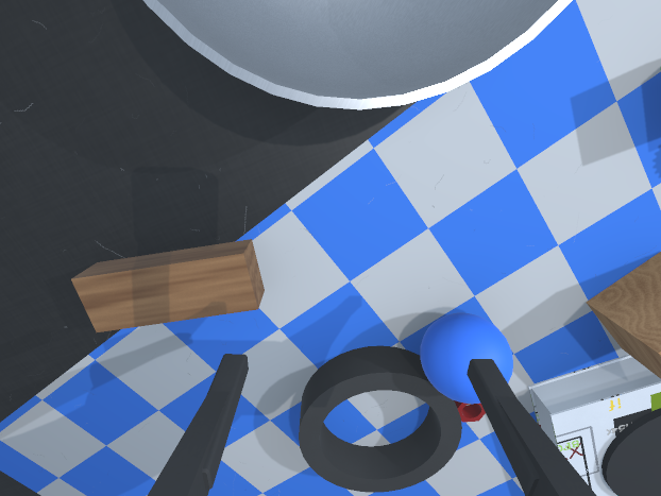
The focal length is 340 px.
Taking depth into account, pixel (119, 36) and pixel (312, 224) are 12.4 cm apart.
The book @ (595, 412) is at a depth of 20.6 cm.
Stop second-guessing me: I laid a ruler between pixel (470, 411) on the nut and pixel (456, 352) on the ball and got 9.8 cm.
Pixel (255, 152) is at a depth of 18.7 cm.
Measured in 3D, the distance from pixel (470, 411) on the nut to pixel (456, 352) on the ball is 9.8 cm.
